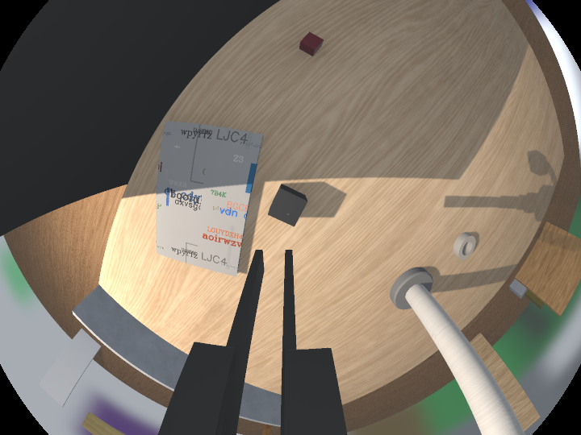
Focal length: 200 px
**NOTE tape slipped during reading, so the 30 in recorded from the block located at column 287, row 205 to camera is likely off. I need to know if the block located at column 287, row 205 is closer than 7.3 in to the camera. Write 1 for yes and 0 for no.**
0

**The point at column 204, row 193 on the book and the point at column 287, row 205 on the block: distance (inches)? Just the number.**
4.6

